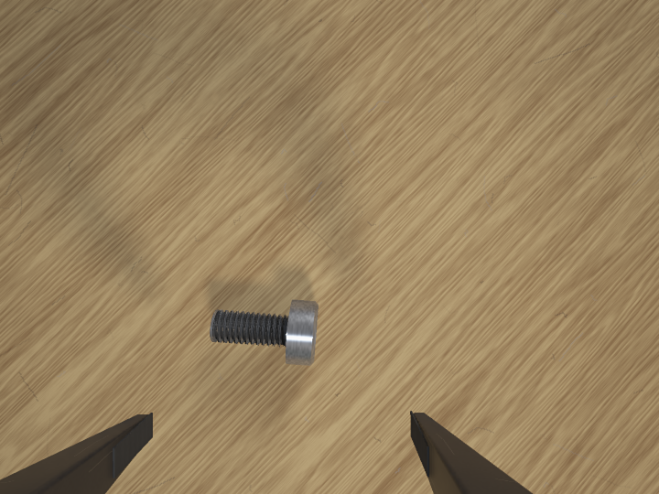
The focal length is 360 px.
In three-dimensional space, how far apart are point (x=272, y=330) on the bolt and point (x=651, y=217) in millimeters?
211

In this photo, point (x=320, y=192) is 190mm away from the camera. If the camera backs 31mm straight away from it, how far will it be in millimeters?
221

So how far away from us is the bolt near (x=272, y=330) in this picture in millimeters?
165

